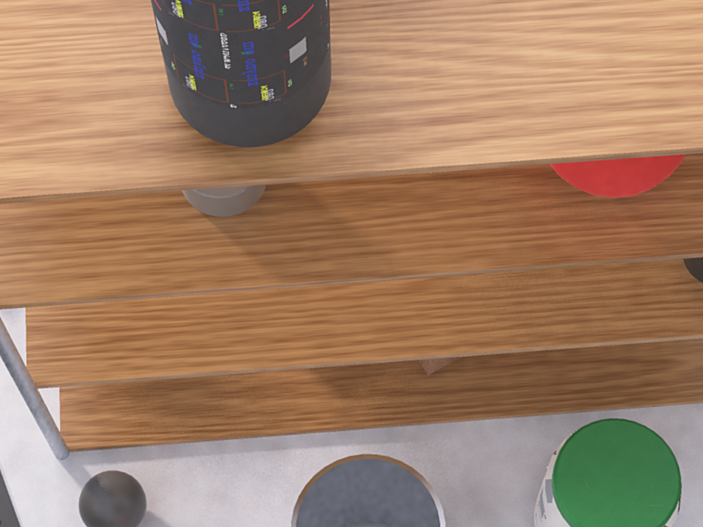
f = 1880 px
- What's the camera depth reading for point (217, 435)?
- Approximately 122.4 cm.
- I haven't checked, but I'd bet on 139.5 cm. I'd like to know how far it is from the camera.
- About 122.4 cm.
